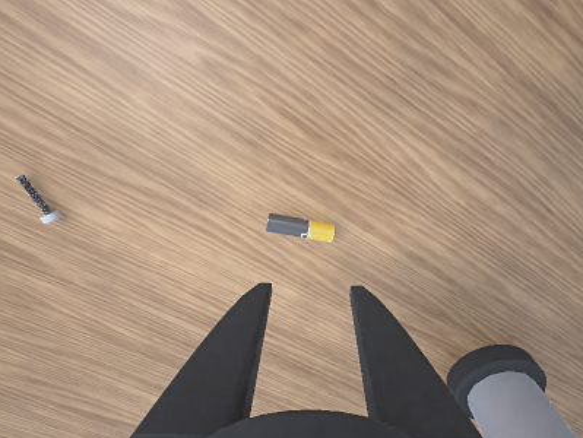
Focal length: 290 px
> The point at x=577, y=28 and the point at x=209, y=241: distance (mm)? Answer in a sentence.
A straight line from the point at x=577, y=28 to the point at x=209, y=241 would be 285 mm long.
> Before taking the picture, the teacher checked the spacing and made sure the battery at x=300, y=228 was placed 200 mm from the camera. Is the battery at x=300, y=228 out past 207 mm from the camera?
No
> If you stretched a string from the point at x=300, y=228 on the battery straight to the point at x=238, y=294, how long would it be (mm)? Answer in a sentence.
Measured in 3D, the distance from the point at x=300, y=228 on the battery to the point at x=238, y=294 is 86 mm.
